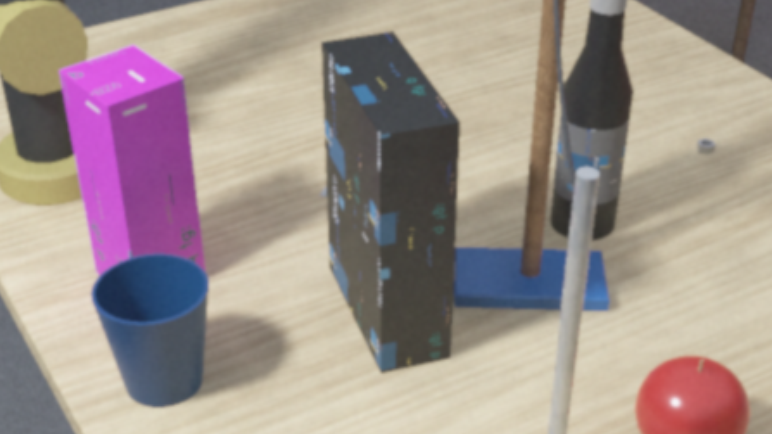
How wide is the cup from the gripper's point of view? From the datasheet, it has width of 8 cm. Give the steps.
True size ≈ 8.0 cm (given)
So the width is 8.0 cm.
